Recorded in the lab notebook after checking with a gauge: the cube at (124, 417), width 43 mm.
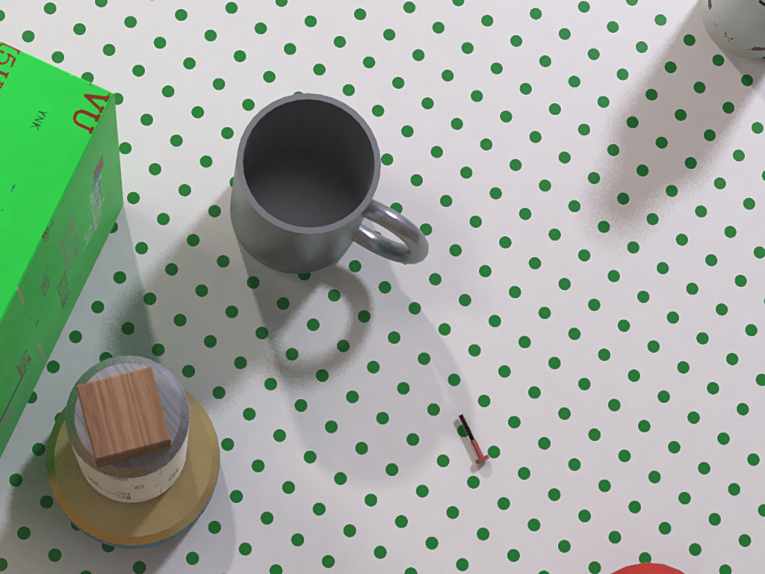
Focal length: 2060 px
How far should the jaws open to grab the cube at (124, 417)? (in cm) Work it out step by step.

Real span = 4.3 cm (given)
No estimate is needed, so the answer is 4.3 cm.
